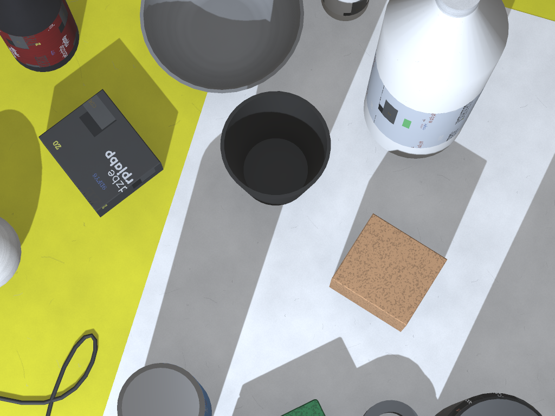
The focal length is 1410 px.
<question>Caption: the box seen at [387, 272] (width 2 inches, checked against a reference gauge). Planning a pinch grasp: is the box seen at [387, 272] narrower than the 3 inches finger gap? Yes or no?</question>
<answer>yes</answer>
